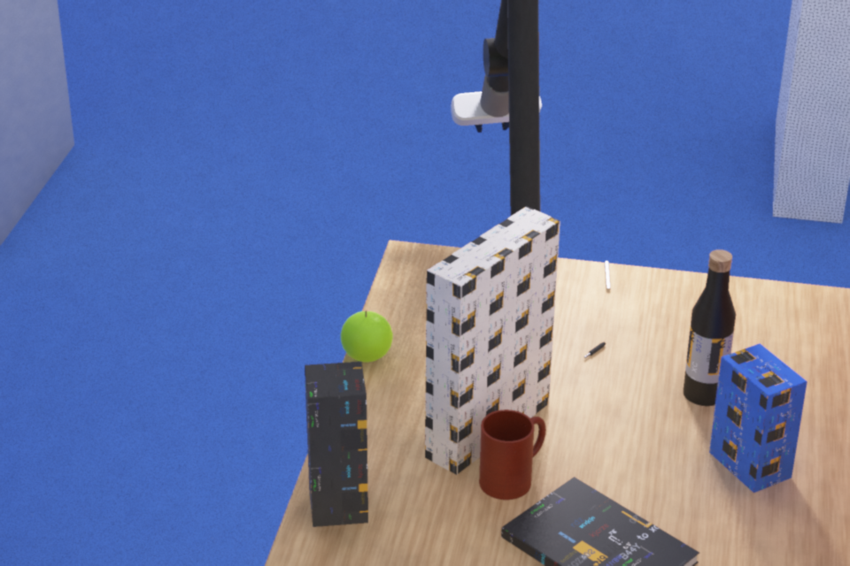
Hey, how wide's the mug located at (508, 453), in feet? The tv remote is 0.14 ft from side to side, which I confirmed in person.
0.2 ft.
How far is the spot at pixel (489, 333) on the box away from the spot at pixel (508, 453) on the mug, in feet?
0.5 ft.
